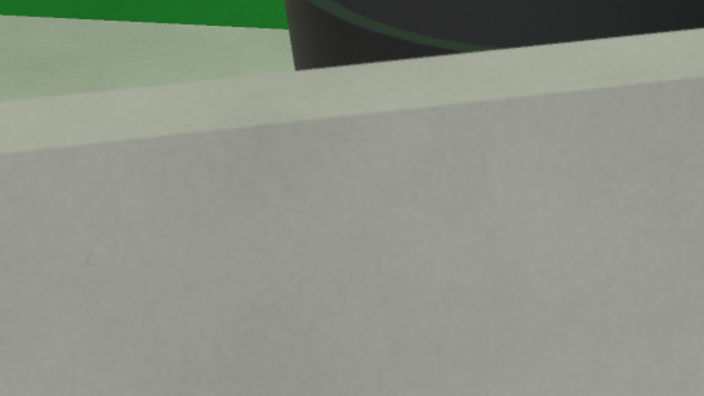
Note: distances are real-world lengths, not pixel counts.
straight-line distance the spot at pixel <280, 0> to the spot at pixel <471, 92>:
49 centimetres
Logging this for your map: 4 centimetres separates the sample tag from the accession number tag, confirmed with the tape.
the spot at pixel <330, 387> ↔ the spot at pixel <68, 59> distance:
34 centimetres
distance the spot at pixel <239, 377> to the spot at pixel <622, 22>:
20 centimetres
